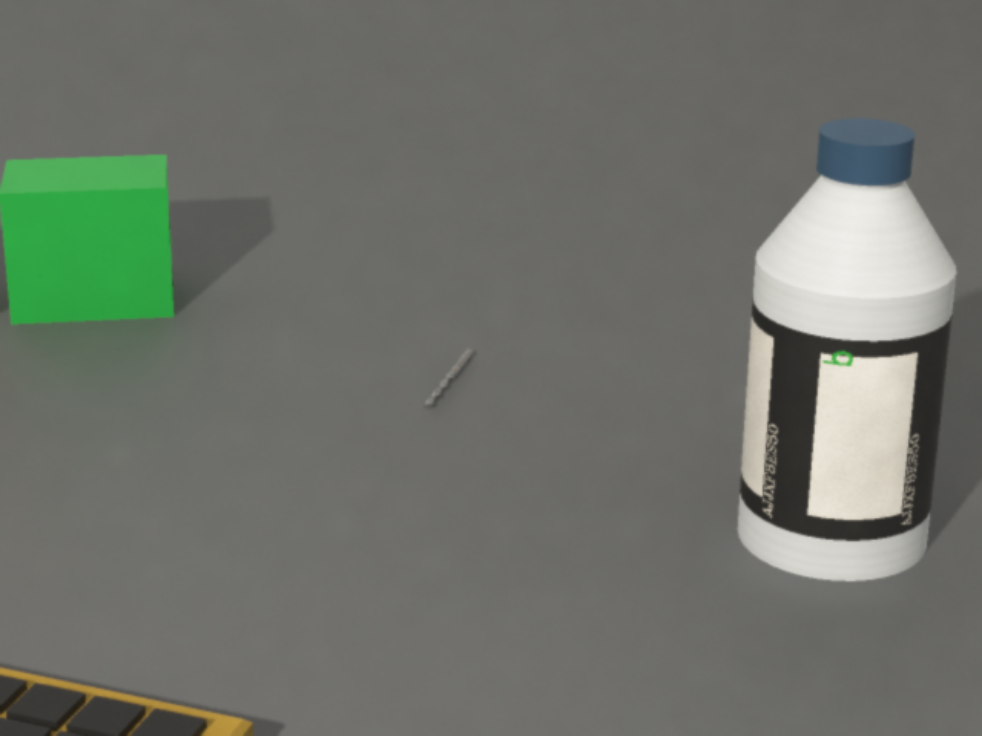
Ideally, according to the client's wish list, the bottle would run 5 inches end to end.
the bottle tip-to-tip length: 6 inches
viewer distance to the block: 34 inches
